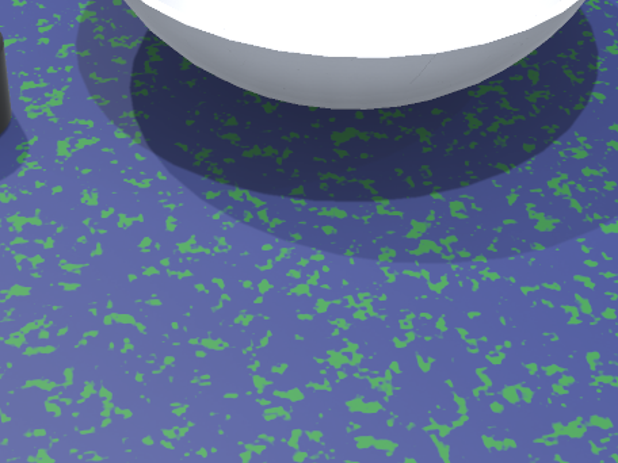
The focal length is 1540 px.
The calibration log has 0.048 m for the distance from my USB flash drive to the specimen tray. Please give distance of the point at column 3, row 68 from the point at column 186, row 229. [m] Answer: 0.066
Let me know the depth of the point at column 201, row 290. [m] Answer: 0.361
